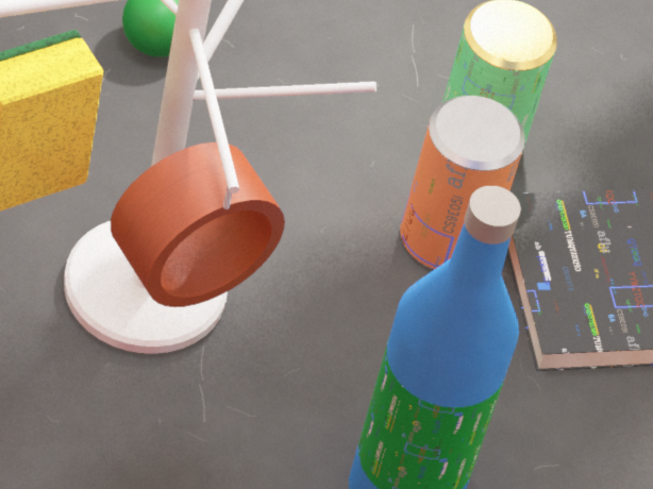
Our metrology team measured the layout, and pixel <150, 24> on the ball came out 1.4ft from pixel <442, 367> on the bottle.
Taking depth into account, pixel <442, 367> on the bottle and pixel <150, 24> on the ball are 1.4ft apart.
